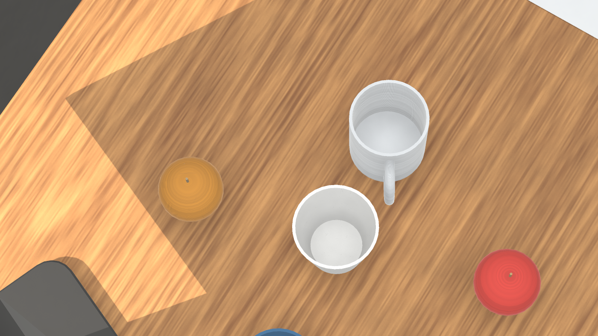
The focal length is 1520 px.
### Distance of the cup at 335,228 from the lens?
About 5.1 feet.

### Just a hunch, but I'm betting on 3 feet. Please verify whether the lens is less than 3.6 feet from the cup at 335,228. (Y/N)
N

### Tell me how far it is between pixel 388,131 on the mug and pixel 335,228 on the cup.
Roughly 0.4 feet.

